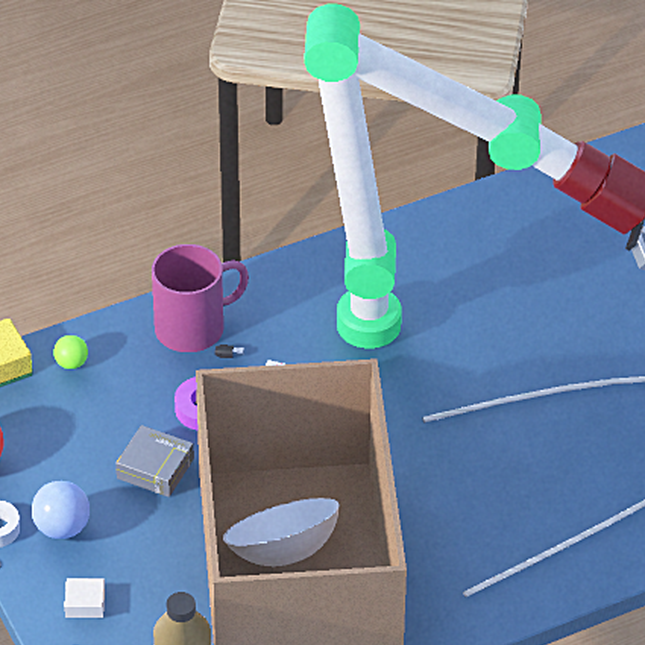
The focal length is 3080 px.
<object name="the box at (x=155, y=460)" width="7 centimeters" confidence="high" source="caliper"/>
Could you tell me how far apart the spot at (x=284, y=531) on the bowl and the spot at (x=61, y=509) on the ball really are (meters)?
about 0.24 meters
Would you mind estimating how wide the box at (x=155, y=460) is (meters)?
0.07 meters
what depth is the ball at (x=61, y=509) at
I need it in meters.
about 3.27 meters
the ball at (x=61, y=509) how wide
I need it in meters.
about 0.06 meters
